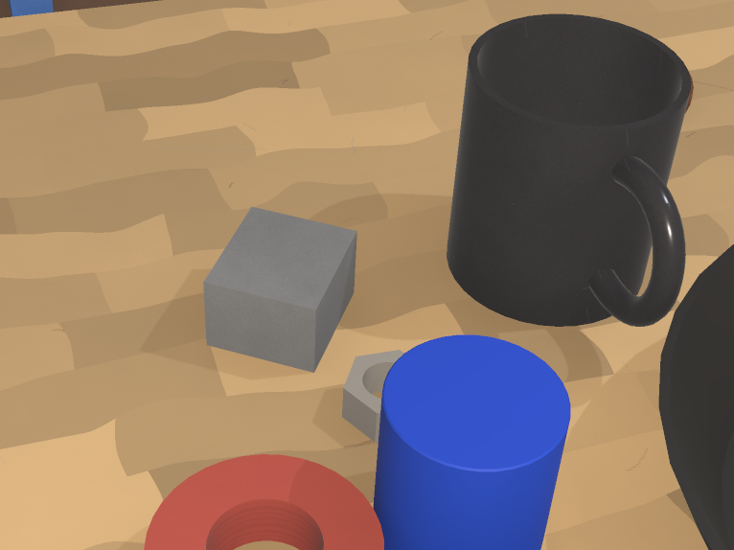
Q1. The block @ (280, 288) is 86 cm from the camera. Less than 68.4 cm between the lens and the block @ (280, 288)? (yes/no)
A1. no

